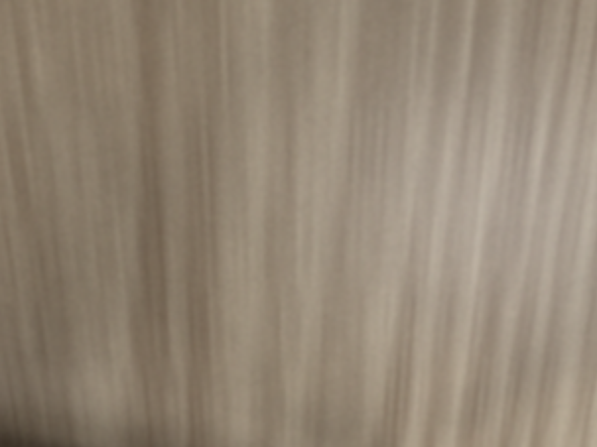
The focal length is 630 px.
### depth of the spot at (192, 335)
13 cm

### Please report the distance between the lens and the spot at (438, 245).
13.4 cm

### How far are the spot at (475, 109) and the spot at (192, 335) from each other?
7 cm

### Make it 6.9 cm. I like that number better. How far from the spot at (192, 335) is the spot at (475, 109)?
7 cm

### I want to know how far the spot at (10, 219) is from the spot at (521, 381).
11.3 cm

